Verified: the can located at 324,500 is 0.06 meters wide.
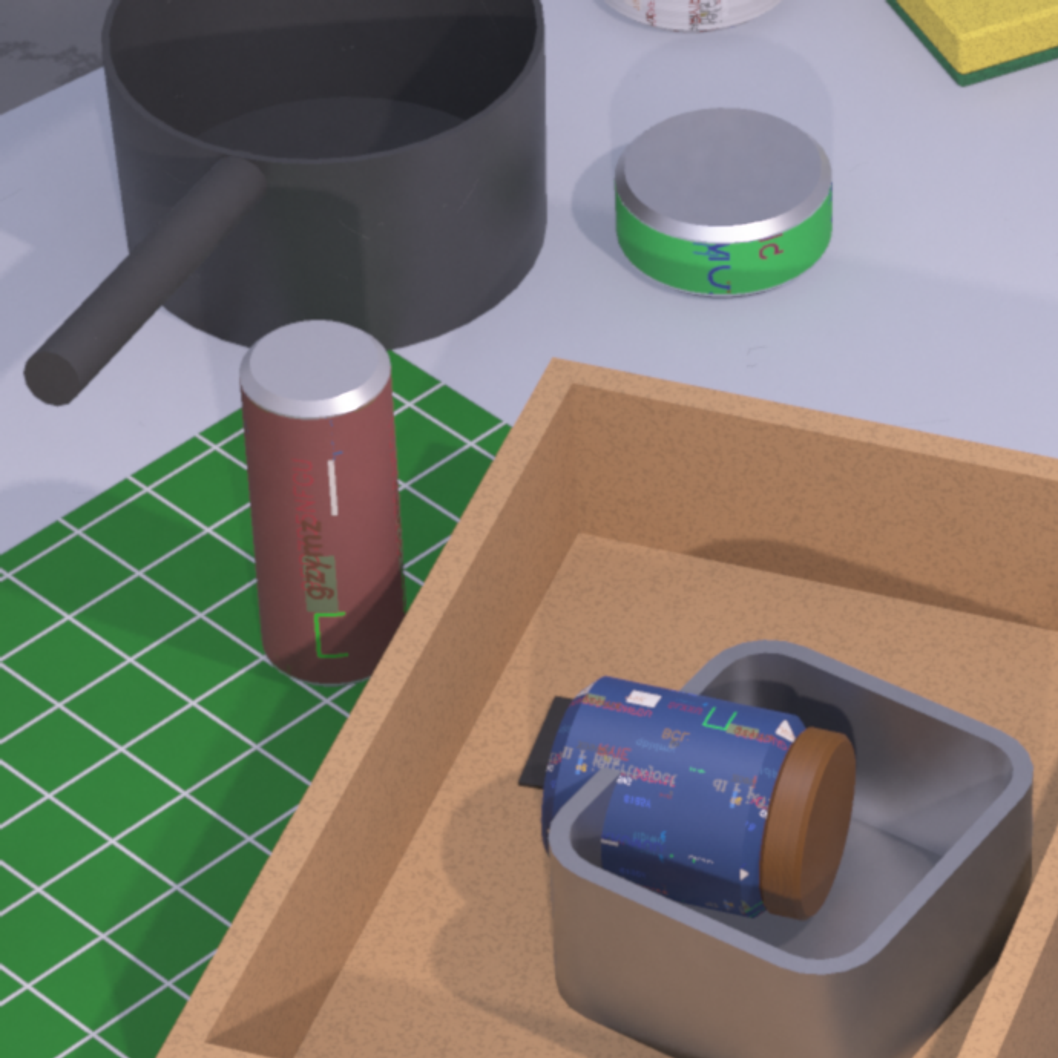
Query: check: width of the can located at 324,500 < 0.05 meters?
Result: nope
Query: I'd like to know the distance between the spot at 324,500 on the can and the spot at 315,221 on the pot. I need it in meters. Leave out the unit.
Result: 0.22
